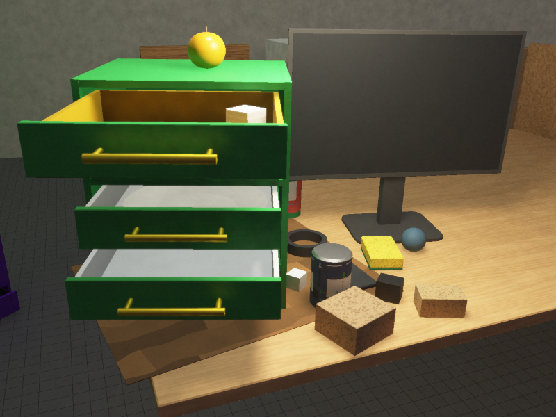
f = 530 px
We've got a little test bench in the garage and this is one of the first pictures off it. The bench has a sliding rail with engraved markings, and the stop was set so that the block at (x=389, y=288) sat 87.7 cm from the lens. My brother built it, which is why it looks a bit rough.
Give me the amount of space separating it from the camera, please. 87.7 cm
